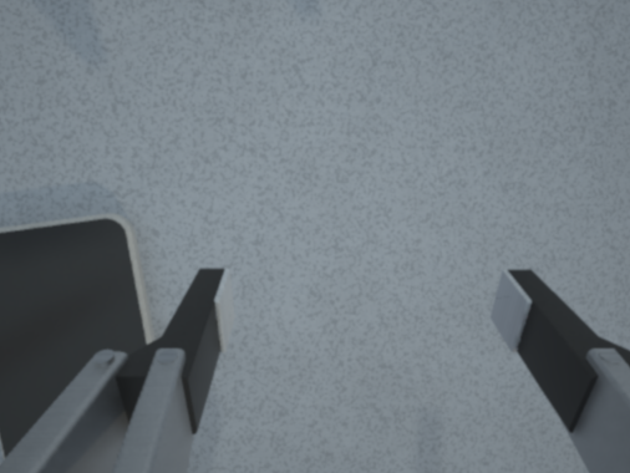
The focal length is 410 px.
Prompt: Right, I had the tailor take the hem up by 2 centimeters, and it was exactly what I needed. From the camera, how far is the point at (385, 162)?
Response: 20 centimeters

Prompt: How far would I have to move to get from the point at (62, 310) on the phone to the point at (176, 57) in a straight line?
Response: 12 centimeters

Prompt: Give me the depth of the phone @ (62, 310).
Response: 18 centimeters

